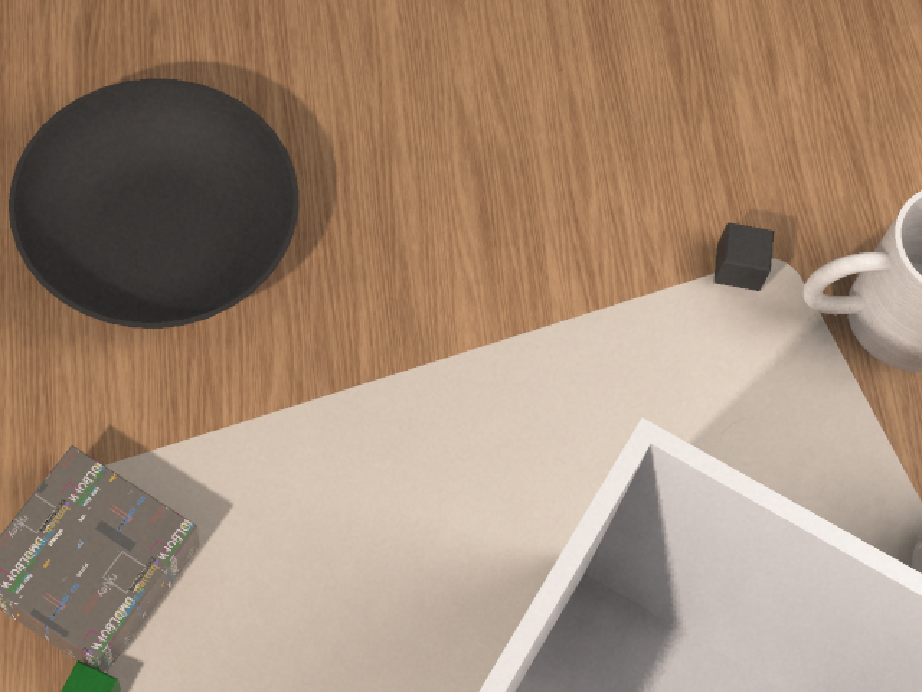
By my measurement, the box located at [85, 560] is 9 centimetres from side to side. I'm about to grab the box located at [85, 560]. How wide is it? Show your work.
Physical size = 9.0 cm (given)
No estimate is needed, so the answer is 9.0 cm.
